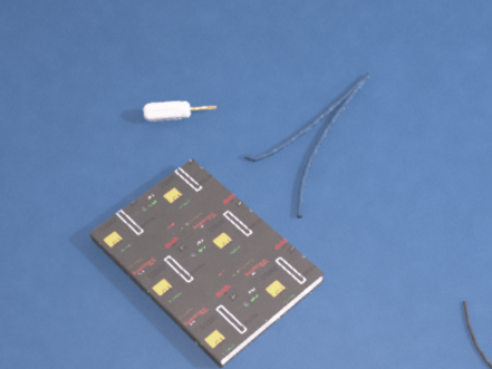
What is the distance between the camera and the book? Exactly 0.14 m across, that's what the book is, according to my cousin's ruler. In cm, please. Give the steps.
True size ≈ 14.0 cm, as given
Edge pixels: (159, 305), (252, 210)
Size in pixels = √((252 - 159)² + (305 - 210)²) = 133 px
Focal length ≈ 830 px
Depth = focal length · true size / size in pixels = 830 · 14.0 / 133 = 87.4 cm
